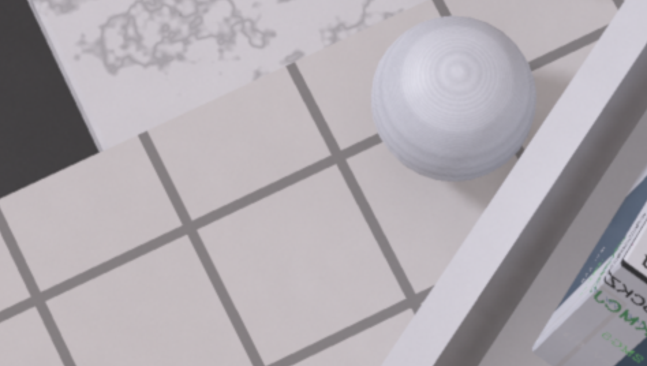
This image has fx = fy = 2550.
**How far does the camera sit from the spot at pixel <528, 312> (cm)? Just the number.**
88.1

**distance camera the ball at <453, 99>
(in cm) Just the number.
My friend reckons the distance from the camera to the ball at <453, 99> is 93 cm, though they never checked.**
84.8

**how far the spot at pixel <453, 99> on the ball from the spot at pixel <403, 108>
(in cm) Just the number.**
1.8

